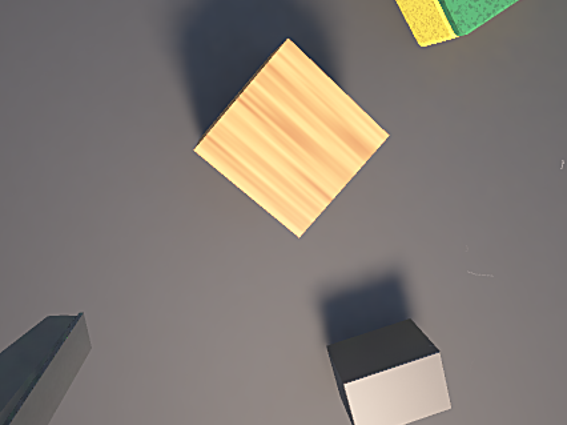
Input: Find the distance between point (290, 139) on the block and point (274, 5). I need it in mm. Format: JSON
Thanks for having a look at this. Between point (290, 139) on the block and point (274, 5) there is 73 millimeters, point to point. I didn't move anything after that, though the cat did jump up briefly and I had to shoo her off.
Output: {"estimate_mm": 73}
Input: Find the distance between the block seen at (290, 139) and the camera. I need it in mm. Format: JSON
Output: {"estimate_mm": 157}
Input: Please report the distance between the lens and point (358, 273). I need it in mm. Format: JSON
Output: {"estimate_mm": 228}
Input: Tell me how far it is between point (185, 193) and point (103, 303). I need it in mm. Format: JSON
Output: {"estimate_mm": 66}
